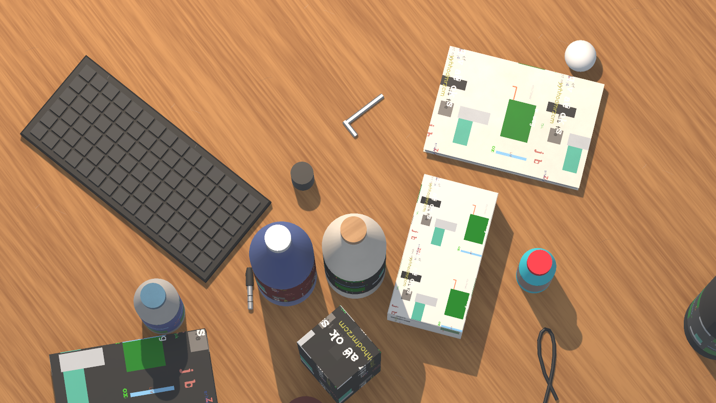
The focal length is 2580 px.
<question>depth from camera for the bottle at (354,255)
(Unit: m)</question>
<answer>3 meters</answer>
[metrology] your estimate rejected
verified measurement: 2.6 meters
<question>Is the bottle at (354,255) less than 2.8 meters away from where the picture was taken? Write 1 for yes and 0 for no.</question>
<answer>1</answer>
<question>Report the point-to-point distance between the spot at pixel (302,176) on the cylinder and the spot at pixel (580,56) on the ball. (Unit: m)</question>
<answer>0.3 meters</answer>
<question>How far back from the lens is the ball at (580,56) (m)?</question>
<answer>2.8 meters</answer>
